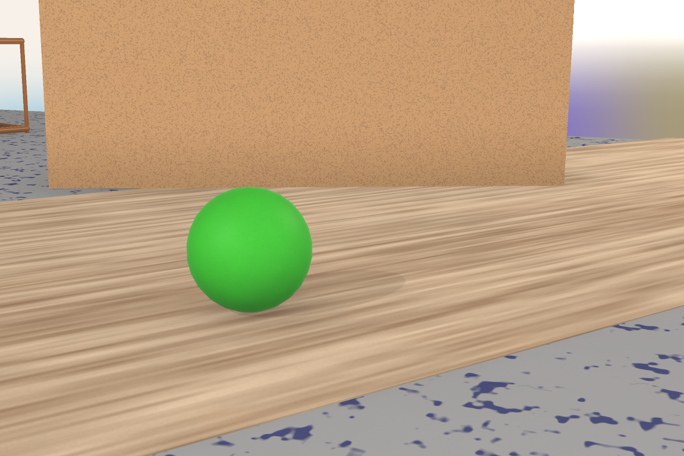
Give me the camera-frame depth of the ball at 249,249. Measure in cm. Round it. 27 cm
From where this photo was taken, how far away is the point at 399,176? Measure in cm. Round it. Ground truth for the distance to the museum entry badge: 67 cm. 54 cm
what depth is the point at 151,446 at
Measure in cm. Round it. 20 cm
